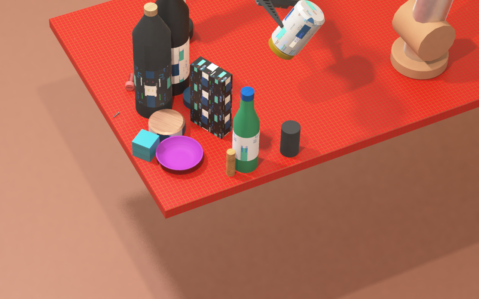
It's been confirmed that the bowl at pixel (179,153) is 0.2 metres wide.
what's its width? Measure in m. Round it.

0.2 metres

